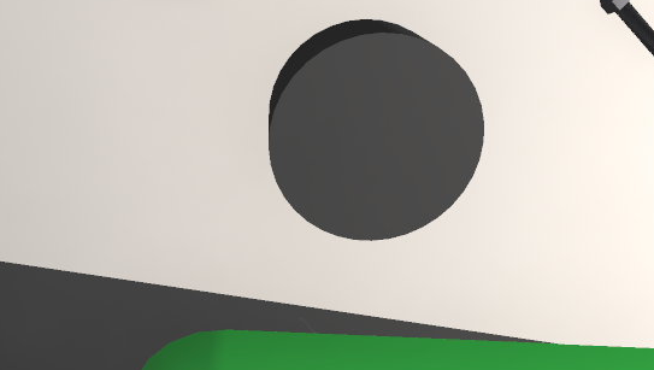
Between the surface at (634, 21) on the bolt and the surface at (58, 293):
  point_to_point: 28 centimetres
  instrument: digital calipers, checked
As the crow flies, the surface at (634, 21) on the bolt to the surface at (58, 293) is 28 centimetres.
